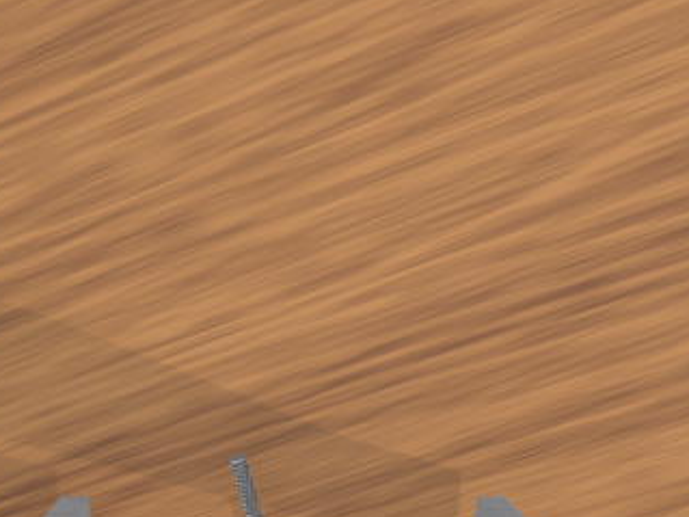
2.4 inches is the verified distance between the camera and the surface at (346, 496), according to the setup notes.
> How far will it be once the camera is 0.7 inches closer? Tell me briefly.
That would be 1.7 inches.
